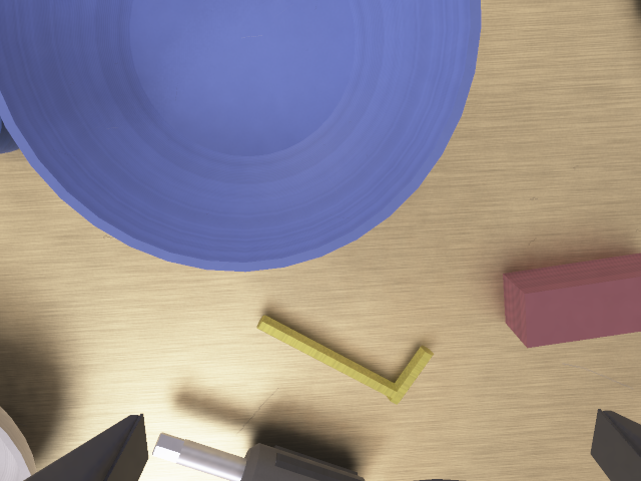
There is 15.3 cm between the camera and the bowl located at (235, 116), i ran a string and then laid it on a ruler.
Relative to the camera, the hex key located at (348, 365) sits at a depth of 17.5 cm.
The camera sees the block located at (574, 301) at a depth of 15.6 cm.
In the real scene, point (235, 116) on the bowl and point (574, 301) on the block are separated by 11.7 cm, point to point.
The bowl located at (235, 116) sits 15.3 cm from the camera.
